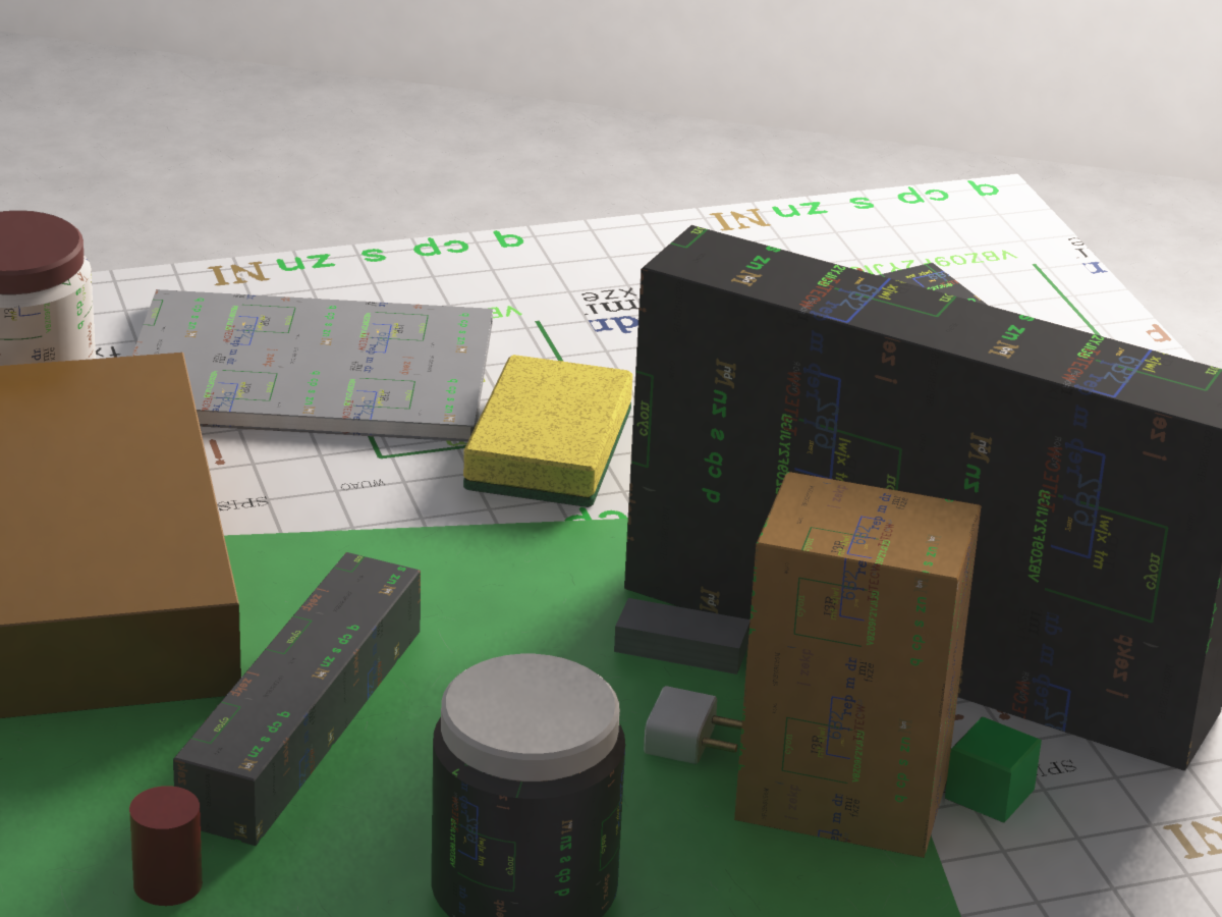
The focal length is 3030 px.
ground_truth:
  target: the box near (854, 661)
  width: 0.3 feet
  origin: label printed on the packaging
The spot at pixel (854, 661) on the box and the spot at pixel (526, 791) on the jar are 0.5 feet apart.
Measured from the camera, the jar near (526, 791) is 3.9 feet away.
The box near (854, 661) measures 0.3 feet across.
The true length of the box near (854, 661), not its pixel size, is 0.5 feet.
